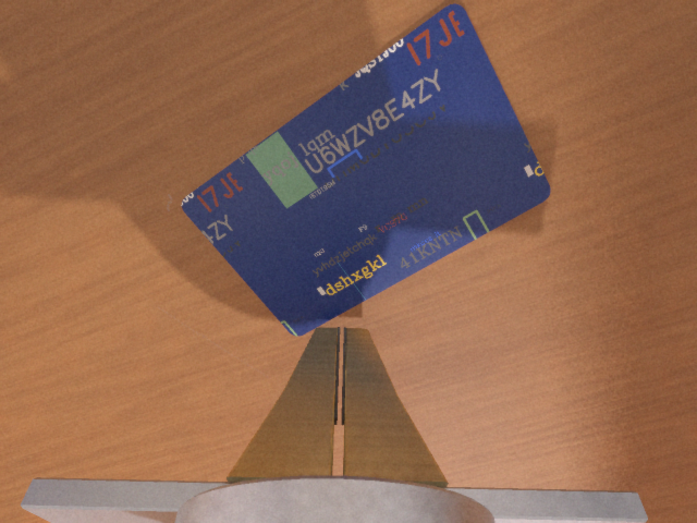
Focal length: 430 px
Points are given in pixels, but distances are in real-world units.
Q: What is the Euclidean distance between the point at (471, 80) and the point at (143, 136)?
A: 3.3 in
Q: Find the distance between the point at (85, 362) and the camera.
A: 5.6 in
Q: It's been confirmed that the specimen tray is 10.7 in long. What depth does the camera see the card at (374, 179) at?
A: 4.4 in
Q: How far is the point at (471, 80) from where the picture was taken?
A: 4 in
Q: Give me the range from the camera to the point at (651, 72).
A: 3.9 in
